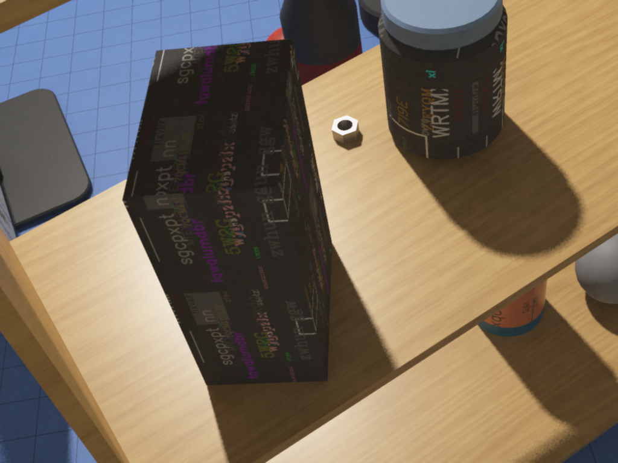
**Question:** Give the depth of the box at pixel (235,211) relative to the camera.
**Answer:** 0.377 m

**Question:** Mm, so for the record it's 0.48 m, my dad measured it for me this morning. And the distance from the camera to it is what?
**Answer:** 0.48 m

